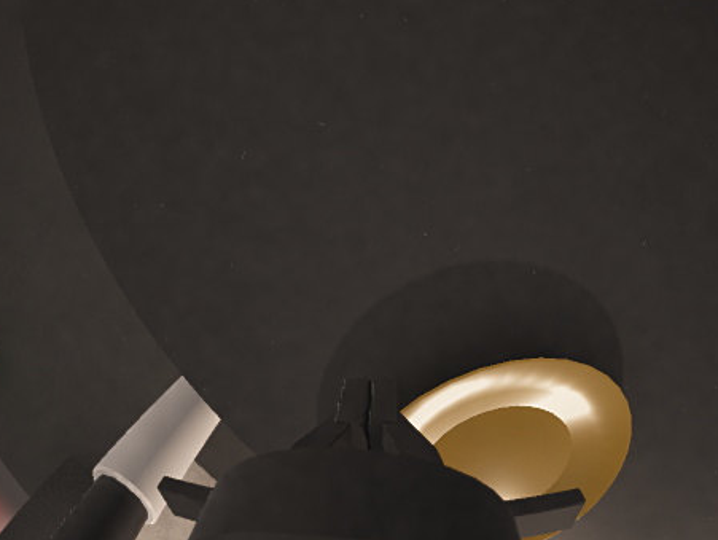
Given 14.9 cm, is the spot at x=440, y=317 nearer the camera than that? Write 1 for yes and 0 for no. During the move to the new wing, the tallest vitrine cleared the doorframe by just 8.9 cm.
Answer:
0
